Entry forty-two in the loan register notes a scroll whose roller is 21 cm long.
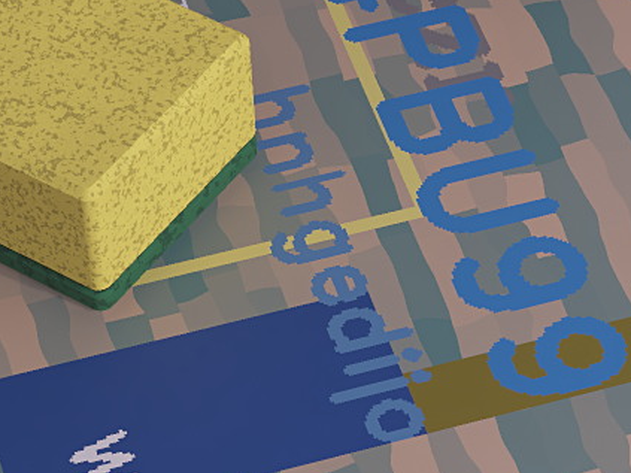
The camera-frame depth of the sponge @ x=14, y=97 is 73.2 cm.
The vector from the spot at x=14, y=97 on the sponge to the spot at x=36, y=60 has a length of 1.3 cm.
